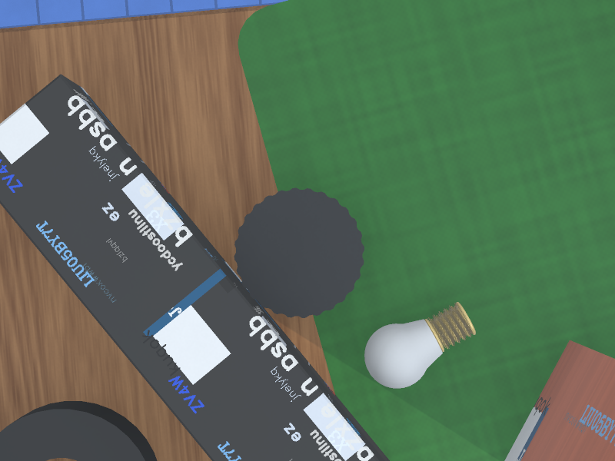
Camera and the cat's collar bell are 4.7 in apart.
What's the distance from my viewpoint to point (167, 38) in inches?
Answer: 16.1 in.
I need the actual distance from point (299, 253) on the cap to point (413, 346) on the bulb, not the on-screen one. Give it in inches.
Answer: 2.1 in.
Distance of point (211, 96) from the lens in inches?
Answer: 16.1 in.
